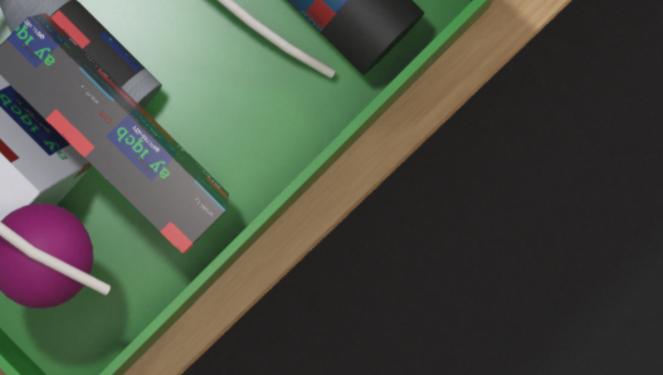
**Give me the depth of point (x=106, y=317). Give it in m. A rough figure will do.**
Depth: 1.5 m.

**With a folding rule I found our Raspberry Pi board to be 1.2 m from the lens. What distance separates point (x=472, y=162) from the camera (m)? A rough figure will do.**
Looks like 2.1 m.

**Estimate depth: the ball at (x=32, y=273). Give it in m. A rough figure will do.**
Around 1.3 m.

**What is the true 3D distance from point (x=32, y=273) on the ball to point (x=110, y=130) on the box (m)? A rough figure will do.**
My estimate is 0.1 m.

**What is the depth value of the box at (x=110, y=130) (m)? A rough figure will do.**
1.3 m, roughly.

